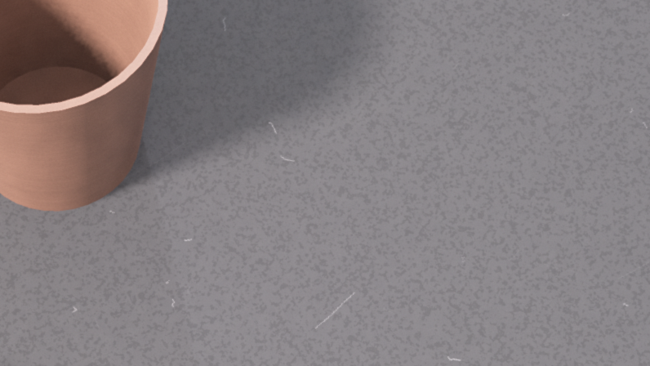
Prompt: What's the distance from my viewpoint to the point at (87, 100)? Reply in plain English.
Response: 0.753 m or so.

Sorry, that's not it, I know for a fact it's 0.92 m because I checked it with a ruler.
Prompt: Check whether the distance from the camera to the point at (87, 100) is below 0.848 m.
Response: no

